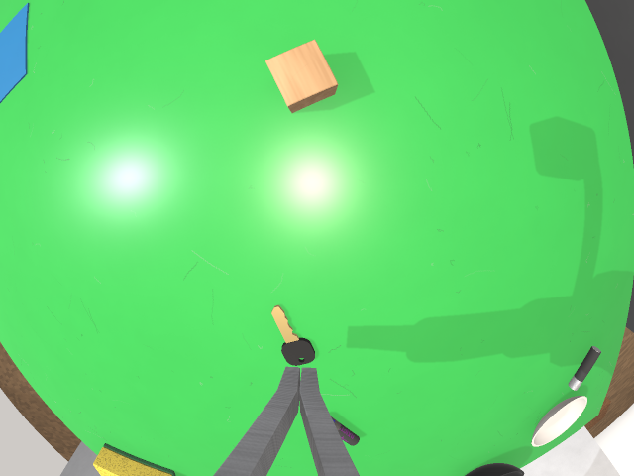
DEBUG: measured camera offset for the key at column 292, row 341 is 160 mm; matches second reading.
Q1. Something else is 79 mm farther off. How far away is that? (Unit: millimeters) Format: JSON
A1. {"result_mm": 239}

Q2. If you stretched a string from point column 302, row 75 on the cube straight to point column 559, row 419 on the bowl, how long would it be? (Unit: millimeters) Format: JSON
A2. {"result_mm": 407}

